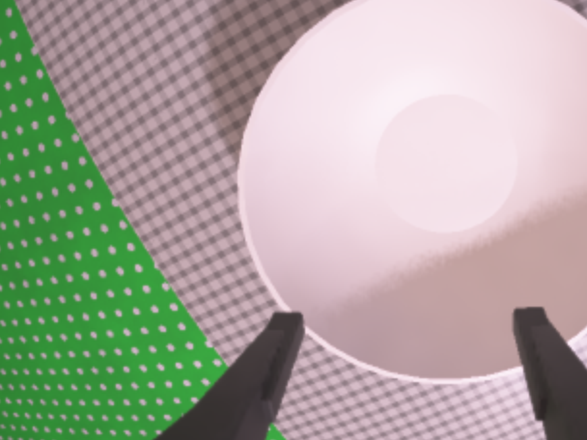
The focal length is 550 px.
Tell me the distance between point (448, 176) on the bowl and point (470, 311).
3 inches

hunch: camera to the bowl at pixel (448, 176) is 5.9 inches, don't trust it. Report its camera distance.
11.3 inches

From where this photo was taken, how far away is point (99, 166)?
13.2 inches

